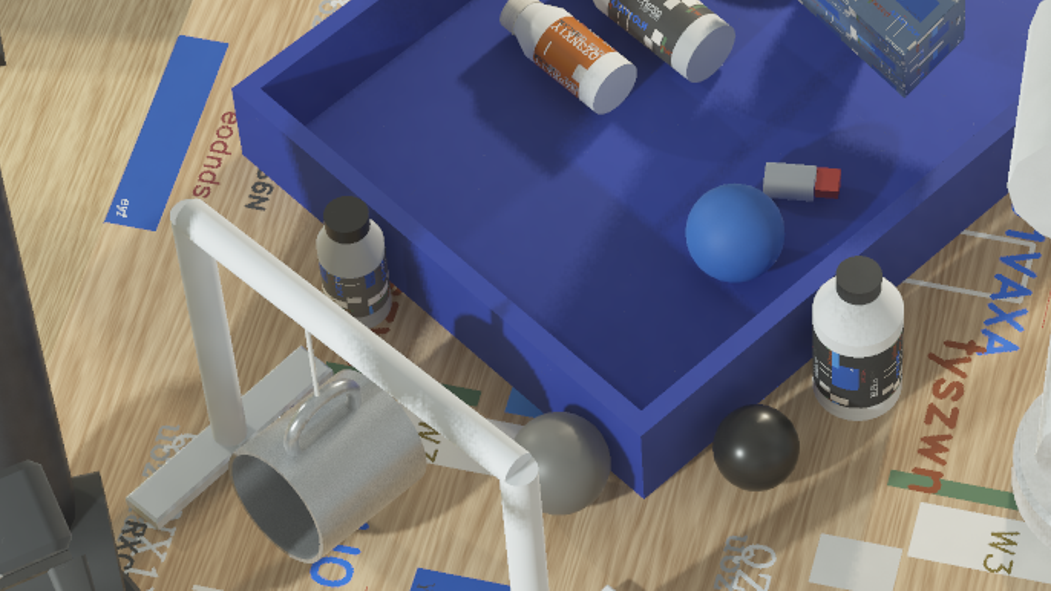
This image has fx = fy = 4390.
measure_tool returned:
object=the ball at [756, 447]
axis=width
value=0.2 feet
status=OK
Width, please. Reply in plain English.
0.2 feet

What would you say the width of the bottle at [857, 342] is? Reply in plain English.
0.2 feet

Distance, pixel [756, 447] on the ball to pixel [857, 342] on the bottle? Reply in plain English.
0.3 feet

